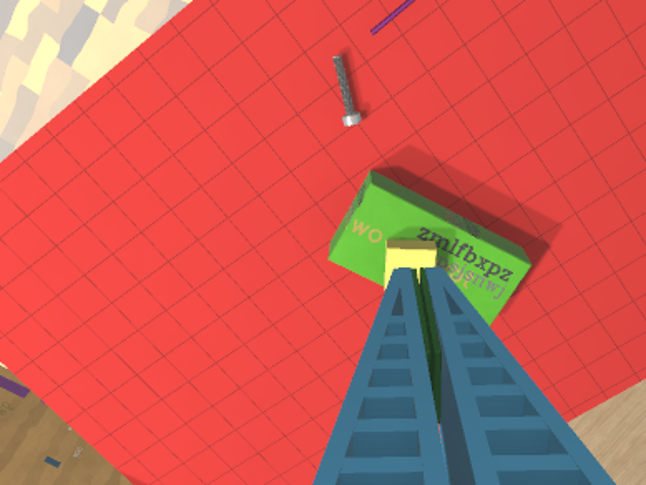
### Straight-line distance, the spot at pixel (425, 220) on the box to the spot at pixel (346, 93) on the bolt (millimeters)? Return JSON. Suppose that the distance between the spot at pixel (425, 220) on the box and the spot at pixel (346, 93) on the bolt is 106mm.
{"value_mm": 106}

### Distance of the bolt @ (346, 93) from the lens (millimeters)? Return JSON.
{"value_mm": 467}

